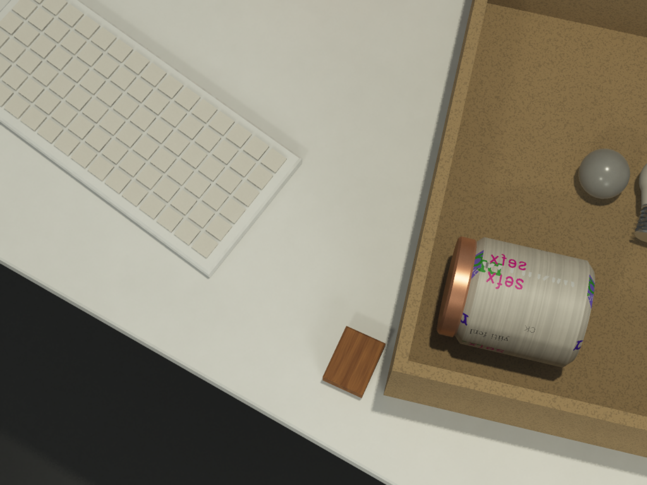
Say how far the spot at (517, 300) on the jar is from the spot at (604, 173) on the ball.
The Euclidean distance from the spot at (517, 300) on the jar to the spot at (604, 173) on the ball measures 154 mm.
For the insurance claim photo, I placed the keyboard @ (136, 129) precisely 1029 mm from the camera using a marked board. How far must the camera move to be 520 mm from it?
That comes to 509 mm.
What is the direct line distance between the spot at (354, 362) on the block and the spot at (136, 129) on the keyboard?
The Euclidean distance from the spot at (354, 362) on the block to the spot at (136, 129) on the keyboard measures 277 mm.
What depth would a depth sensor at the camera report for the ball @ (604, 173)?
Measured from the camera, the ball @ (604, 173) is 991 mm away.
